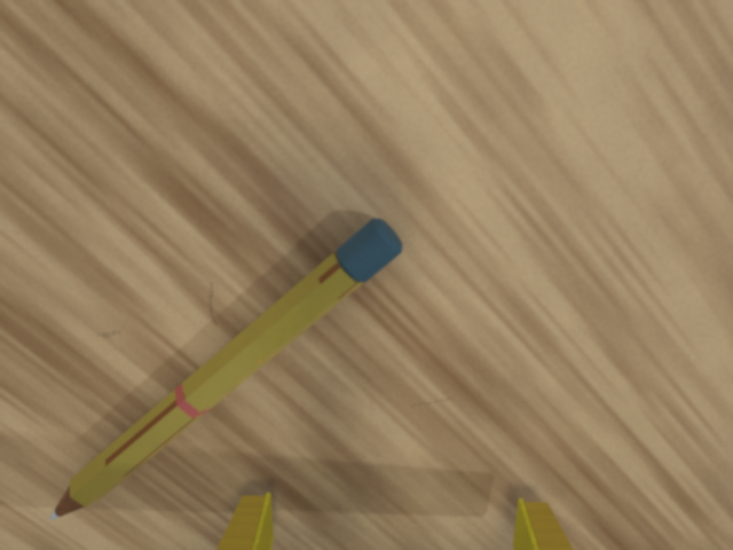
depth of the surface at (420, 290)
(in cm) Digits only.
13.1
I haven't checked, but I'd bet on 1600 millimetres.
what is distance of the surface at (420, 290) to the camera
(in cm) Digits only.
13.1
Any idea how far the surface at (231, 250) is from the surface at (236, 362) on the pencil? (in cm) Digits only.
2.5
